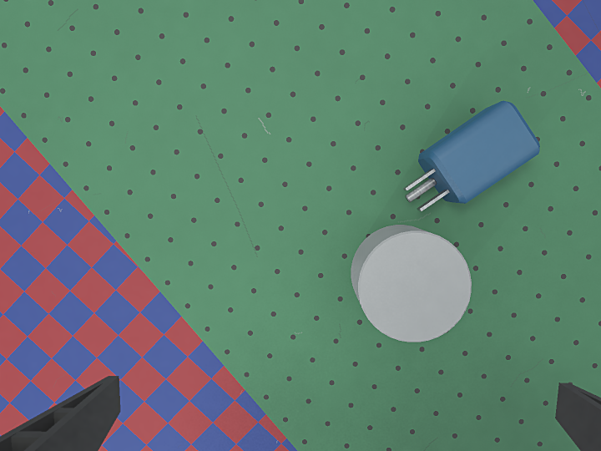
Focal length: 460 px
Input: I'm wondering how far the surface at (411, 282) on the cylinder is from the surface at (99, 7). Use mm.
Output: 220 mm
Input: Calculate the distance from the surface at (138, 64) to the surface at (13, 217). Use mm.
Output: 112 mm
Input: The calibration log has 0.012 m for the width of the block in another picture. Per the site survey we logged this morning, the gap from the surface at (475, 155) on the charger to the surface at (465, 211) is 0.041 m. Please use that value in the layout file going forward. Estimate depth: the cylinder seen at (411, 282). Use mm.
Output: 202 mm
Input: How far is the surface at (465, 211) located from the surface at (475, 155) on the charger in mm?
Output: 41 mm
